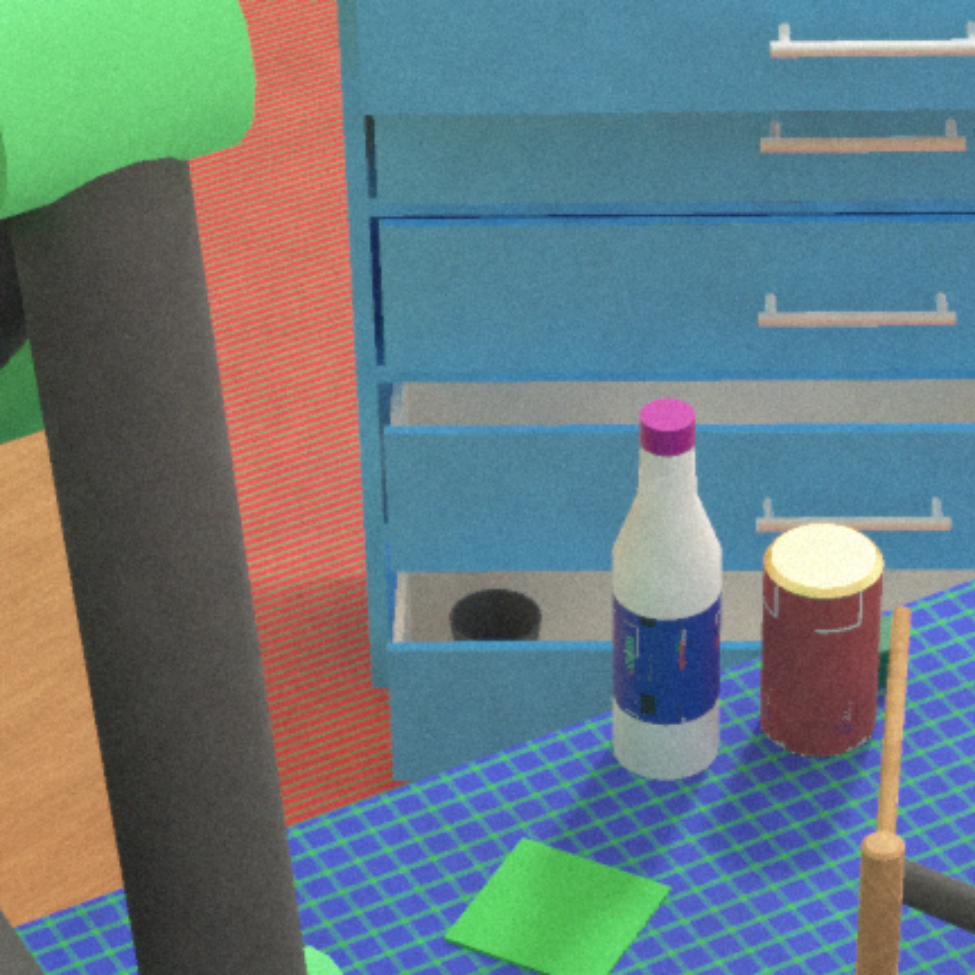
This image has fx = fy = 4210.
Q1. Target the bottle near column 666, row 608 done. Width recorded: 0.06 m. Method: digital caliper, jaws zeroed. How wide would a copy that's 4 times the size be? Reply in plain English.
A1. It works out to 0.24 m.

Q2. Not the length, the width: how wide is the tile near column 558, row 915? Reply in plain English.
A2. 0.09 m wide.

